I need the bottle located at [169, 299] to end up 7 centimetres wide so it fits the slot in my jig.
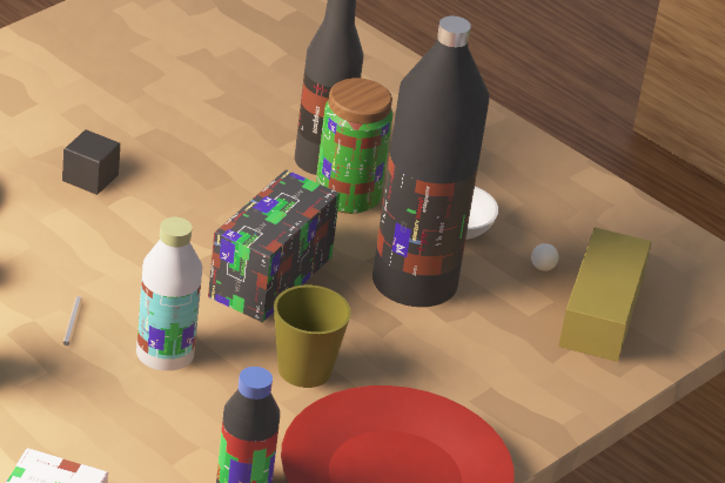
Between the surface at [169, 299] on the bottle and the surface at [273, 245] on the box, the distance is 14 centimetres.
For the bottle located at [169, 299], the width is 5 centimetres.
